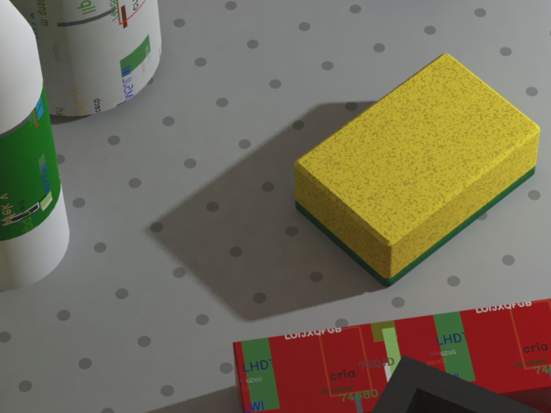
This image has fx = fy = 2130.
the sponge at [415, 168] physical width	7.3 cm.
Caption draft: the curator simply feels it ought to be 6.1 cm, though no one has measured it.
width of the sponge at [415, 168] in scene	7.3 cm.
